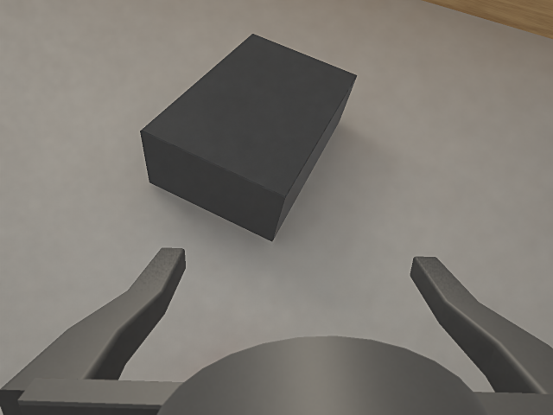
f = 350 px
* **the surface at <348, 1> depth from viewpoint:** 0.55 meters
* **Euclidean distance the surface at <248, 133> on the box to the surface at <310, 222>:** 0.09 meters
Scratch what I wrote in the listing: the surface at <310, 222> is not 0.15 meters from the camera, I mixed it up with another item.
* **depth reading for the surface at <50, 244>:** 0.23 meters
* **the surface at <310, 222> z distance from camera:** 0.28 meters
